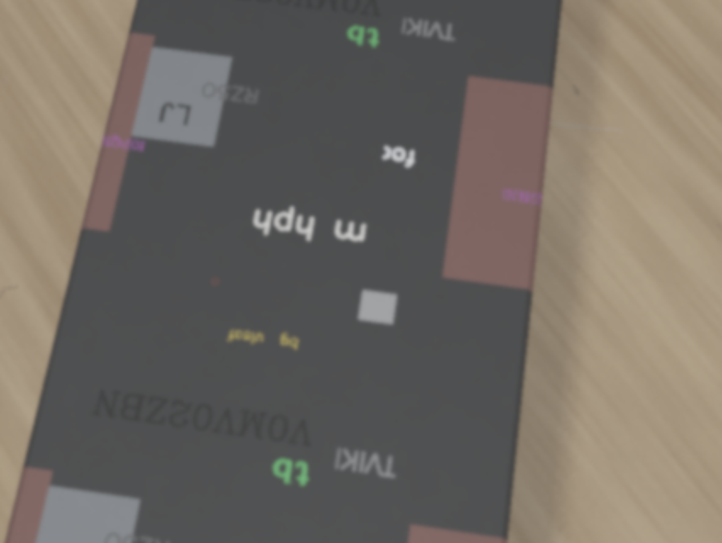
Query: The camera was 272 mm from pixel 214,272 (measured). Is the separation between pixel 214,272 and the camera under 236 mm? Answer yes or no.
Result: no
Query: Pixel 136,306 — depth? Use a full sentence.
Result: Pixel 136,306 is at a depth of 269 mm.
